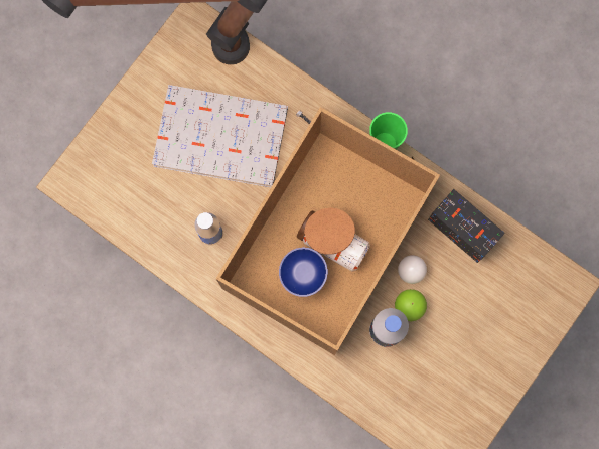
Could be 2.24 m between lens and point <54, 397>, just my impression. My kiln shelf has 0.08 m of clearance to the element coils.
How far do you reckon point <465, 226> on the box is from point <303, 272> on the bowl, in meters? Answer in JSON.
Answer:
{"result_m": 0.33}
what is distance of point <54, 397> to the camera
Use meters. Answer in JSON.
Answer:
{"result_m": 2.99}
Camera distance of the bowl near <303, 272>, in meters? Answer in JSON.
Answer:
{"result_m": 2.21}
